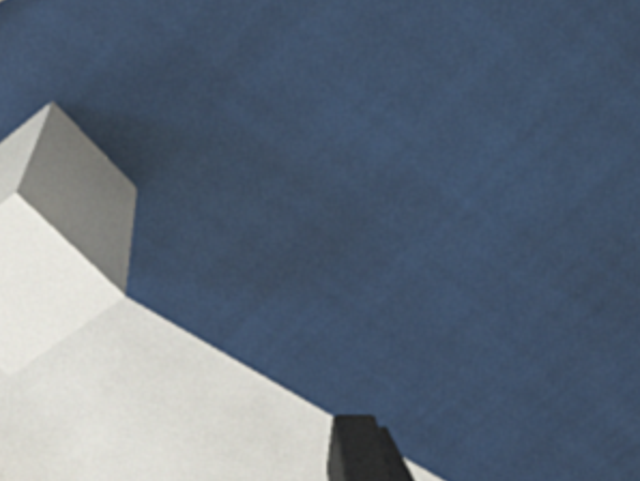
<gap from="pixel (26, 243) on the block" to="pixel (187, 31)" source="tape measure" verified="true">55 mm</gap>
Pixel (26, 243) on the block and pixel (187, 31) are 55 mm apart.
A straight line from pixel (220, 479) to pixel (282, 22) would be 132 mm long.
